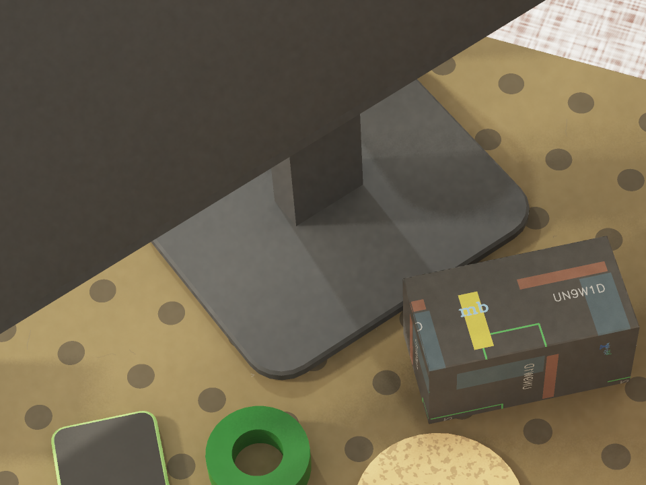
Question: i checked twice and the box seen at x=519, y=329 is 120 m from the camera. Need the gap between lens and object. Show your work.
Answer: 120 m can't be right, so I'll go by the picture.
Physical size ≈ 9.4 cm
Edges: (506, 257), (536, 400)
Size in pixels = sqrt((536 - 506)^2 + (400 - 257)^2) = 146 px
Focal length ≈ 2010 px
Distance = focal length * physical size / size in pixels = 2010 * 9.4 / 146 = 129.4 cm
